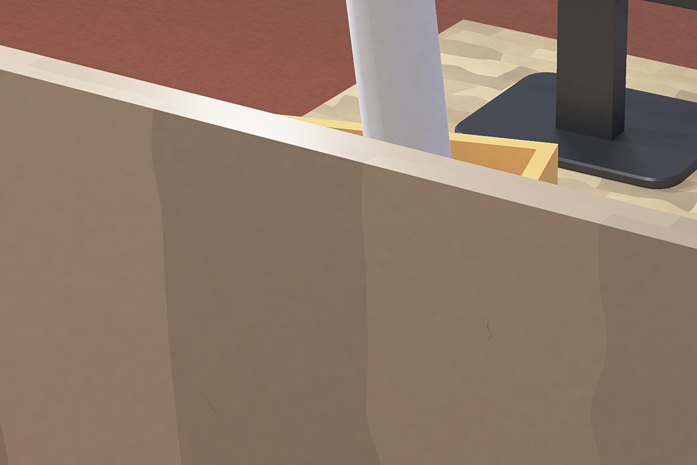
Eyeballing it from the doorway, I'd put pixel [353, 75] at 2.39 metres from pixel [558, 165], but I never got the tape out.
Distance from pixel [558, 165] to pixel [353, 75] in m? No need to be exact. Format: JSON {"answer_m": 2.31}
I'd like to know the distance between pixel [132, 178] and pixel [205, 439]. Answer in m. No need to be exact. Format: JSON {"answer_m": 0.12}
